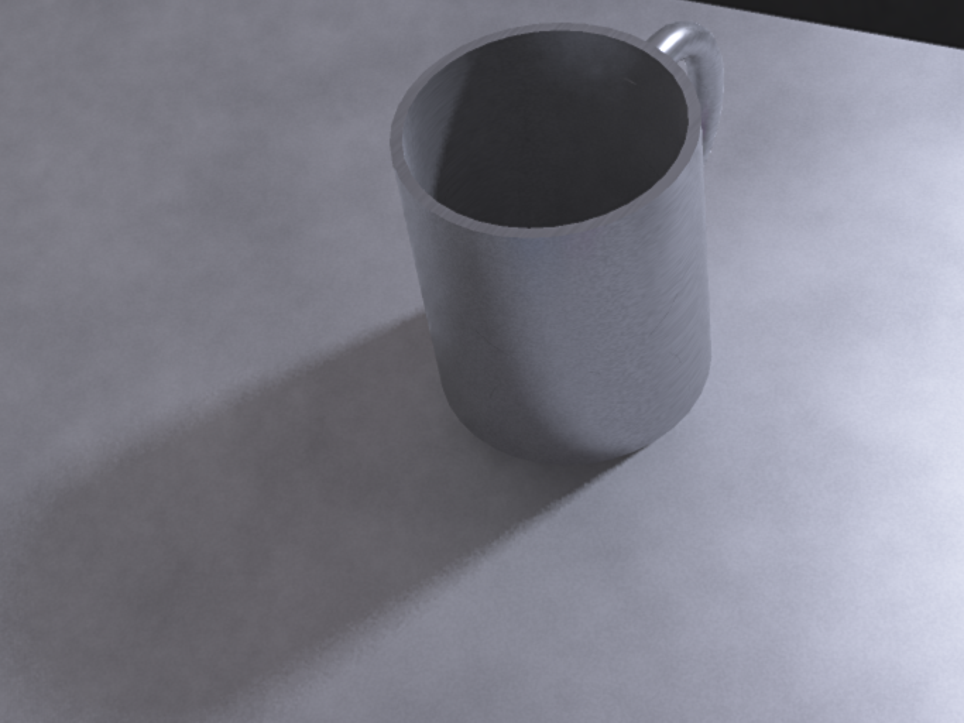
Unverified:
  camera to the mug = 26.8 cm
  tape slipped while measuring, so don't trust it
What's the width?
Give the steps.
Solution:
Distance from the camera ≈ 43.1 cm
Endpoints: (411, 242), (706, 242)
Size in pixels = 706 - 411 = 295 px
Focal length ≈ 1790 px
True size = distance from the camera × size in pixels / focal length = 43.1 × 295 / 1790 = 7.1 cm
